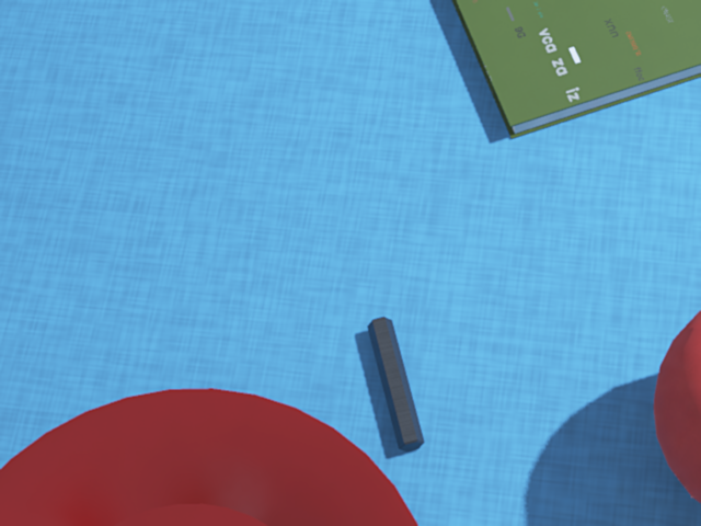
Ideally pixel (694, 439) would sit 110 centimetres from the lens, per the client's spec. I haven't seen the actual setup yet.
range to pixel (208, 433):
60.3 centimetres.
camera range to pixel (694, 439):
53.6 centimetres.
